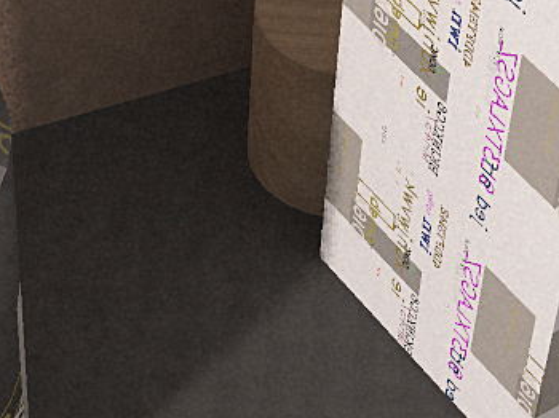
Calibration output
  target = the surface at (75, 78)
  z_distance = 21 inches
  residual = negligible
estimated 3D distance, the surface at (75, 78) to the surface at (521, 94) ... 6.3 inches
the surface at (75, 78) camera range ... 21 inches
